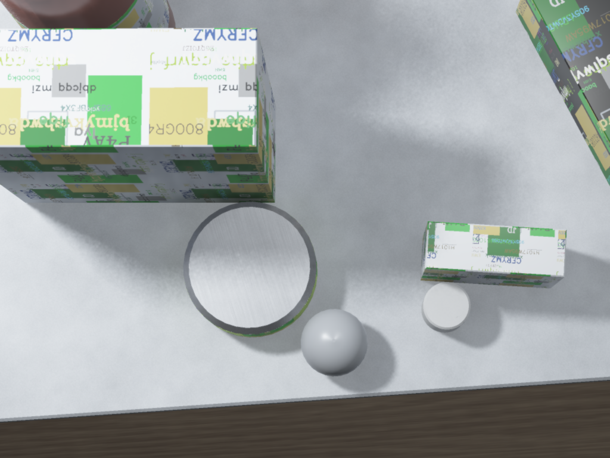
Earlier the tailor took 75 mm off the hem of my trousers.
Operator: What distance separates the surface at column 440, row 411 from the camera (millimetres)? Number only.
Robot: 1853
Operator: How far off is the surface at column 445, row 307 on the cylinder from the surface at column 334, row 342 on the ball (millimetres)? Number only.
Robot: 75
